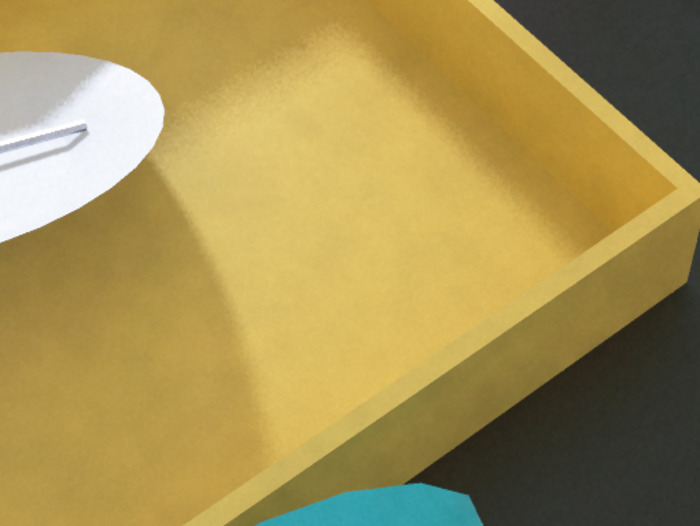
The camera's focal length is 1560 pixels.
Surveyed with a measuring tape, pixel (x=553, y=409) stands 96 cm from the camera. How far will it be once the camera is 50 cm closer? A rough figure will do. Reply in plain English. Going by the figure you gave, it's 46 cm.
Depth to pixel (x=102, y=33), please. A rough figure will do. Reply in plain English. It's 115 cm away.
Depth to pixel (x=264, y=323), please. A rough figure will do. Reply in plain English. 100 cm from the camera.
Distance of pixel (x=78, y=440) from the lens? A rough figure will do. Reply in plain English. It's 96 cm away.
